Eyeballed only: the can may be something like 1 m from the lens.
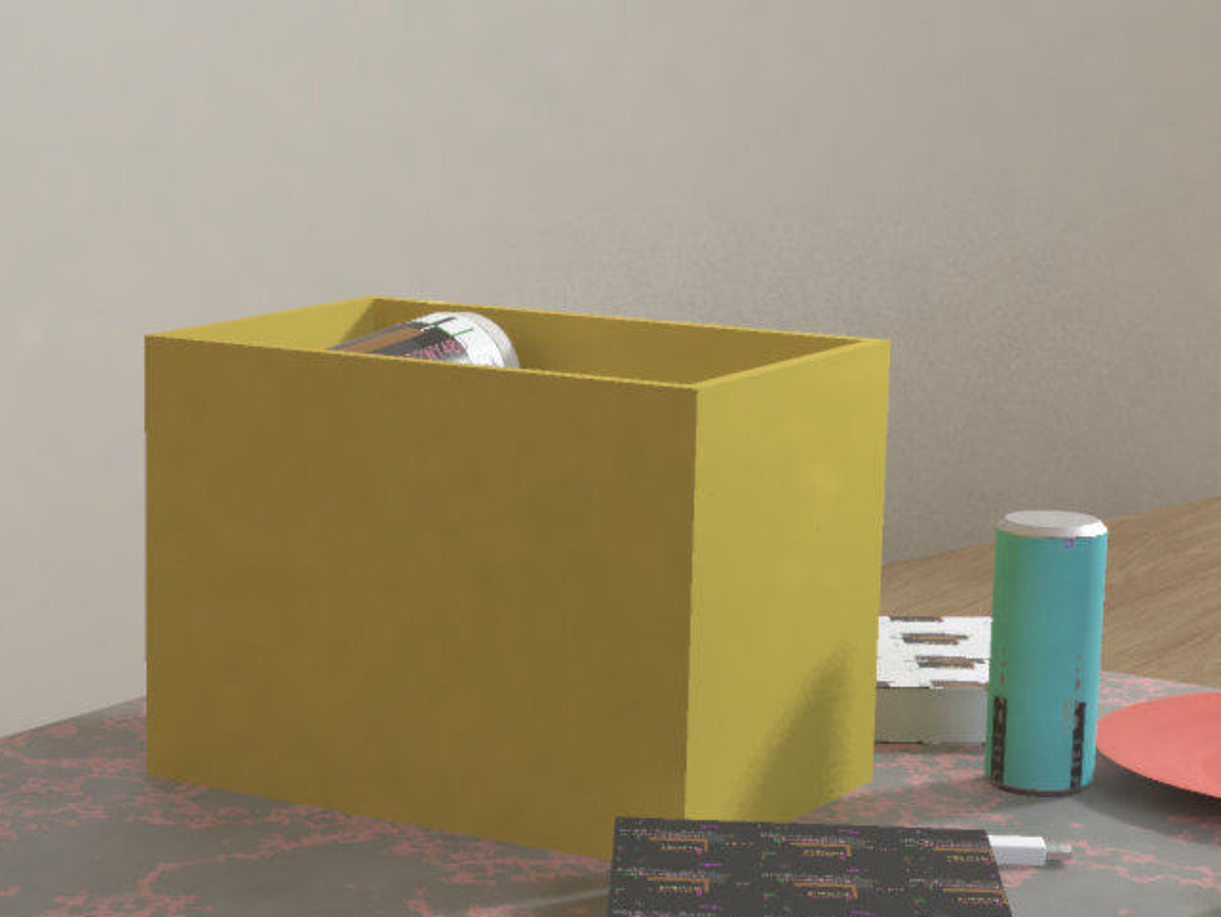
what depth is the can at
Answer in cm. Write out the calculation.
Actual size: about 5.2 cm
Edges: (989, 650), (1100, 656)
Size in pixels = sqrt((1100 - 989)^2 + (656 - 650)^2) = 111 px
Focal length: about 3410 px
Depth = focal length * actual size / size in pixels = 3410 * 5.2 / 111 = 159.7 cm
